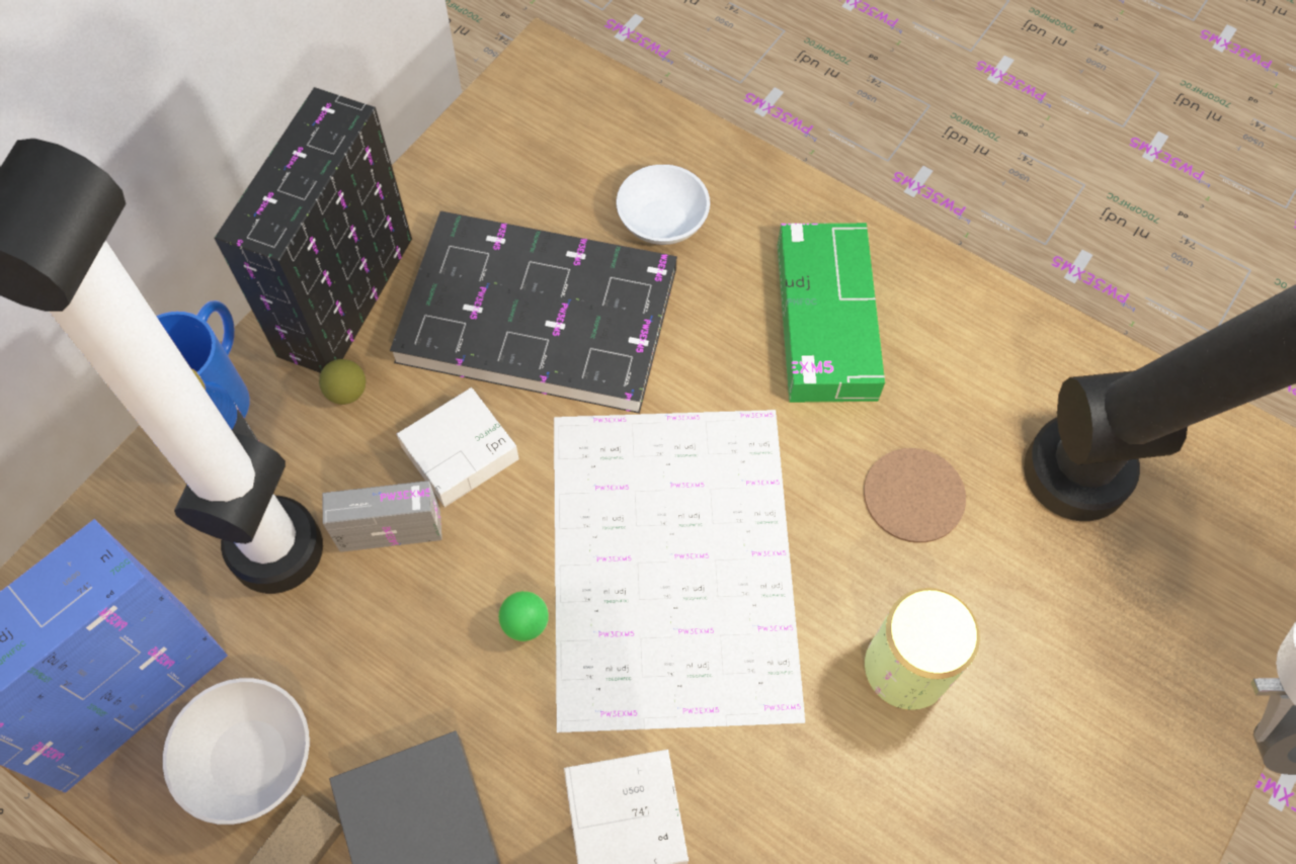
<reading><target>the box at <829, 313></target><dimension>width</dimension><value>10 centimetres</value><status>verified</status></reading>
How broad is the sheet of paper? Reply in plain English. 23.4 centimetres wide.
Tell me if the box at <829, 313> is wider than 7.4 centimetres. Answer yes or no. yes
